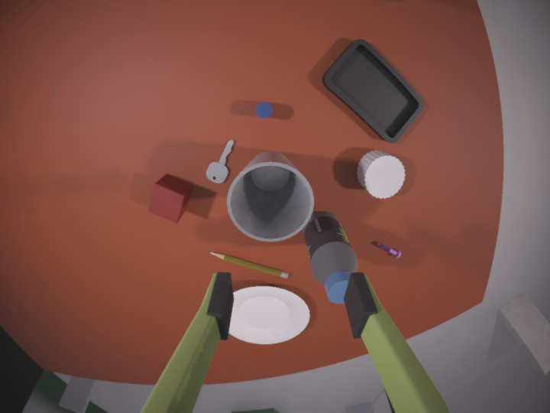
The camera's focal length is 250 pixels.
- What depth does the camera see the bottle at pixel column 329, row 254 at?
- Along the camera's viewing axis, the bottle at pixel column 329, row 254 is 23.4 centimeters out.
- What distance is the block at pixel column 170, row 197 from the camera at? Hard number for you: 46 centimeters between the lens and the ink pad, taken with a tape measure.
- The block at pixel column 170, row 197 has a depth from the camera of 26.1 centimeters.
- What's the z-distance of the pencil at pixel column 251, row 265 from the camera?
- Seen from the camera, the pencil at pixel column 251, row 265 lies at a depth of 33.7 centimeters.
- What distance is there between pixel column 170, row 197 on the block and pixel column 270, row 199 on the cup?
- Going straight from pixel column 170, row 197 on the block to pixel column 270, row 199 on the cup covers 11.2 centimeters.
